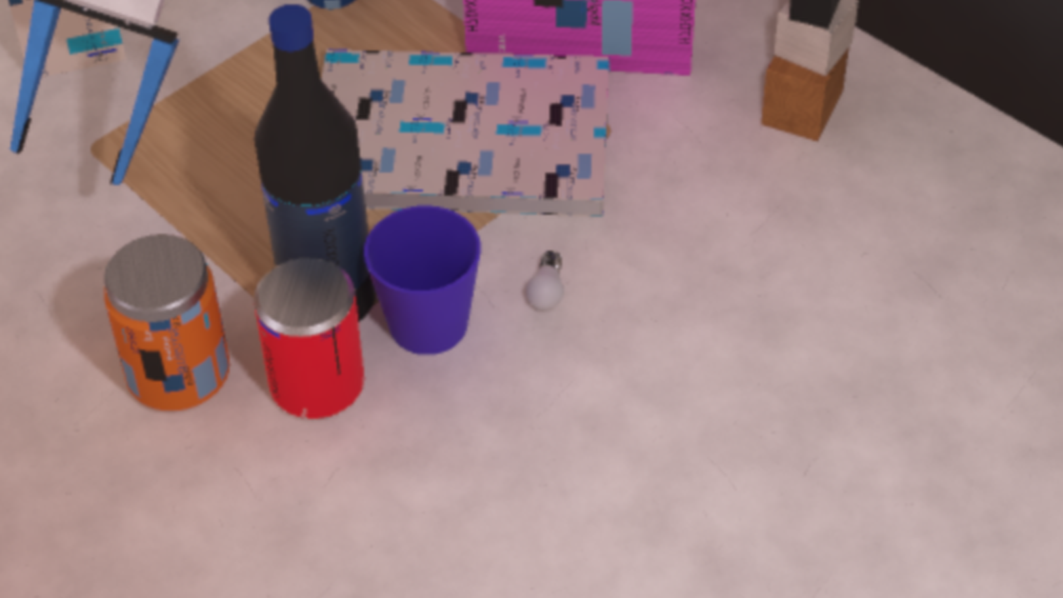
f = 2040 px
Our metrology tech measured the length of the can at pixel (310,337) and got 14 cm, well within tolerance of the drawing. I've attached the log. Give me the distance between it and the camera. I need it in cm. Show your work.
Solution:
Physical size = 14.0 cm (from the question)
Opposite edges: (299, 260), (319, 417)
Size in the image = √((319 - 299)² + (417 - 260)²) = 158 px
Distance = focal length · physical size / size in the image = 2040 · 14.0 / 158 = 180.8 cm
